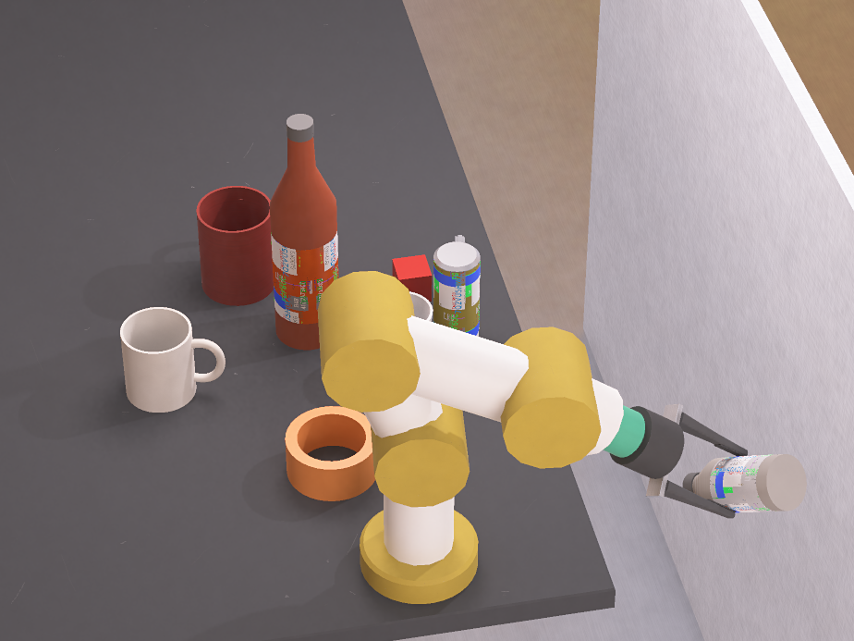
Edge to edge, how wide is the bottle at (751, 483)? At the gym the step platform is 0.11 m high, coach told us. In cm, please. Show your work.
Depth: about 270.1 cm
Edges: (743, 456), (745, 512)
Size in the image = sqrt((745 - 743)^2 + (512 - 456)^2) = 56 px
Focal length: about 2620 px
True size = depth * size in the image / focal length = 270.1 * 56 / 2620 = 5.8 cm
